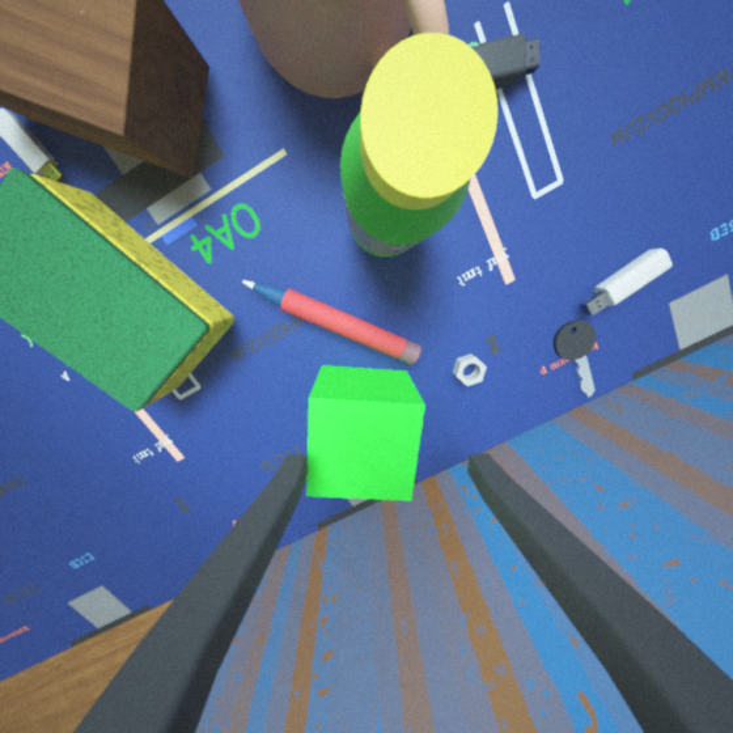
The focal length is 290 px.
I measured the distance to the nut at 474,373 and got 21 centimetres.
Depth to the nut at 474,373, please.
That's 21 centimetres.

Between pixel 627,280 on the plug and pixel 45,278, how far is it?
Straight line: 33 centimetres.

